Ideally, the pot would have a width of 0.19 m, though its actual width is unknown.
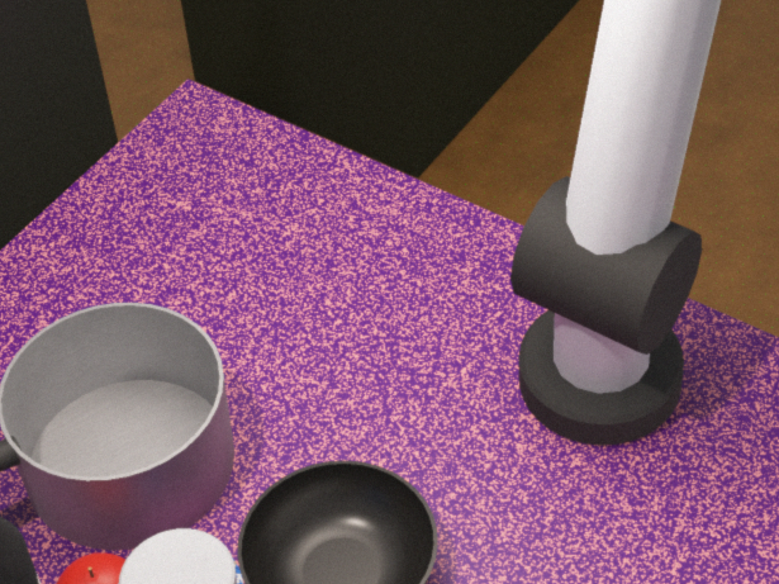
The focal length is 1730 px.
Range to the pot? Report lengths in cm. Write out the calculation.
Real size ~ 19.1 cm
Endpoints: (7, 366), (227, 480)
Size in pixels = sqrt((227 - 7)**2 + (480 - 366)**2) = 248 px
Distance = focal length * real size / size in pixels = 1730 * 19.1 / 248 = 133.2 cm
